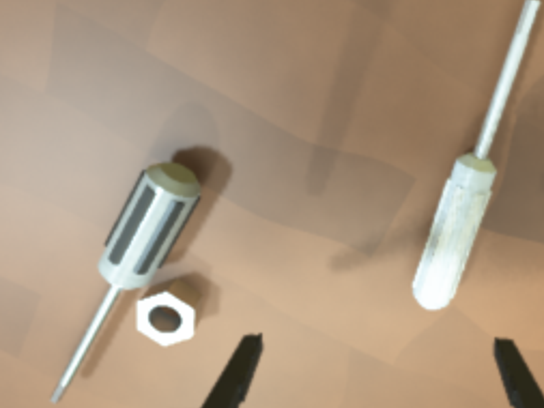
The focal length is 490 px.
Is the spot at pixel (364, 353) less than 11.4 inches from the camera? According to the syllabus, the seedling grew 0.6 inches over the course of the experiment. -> Yep
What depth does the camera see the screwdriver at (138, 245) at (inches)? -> 6.6
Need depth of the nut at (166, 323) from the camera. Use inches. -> 7.6
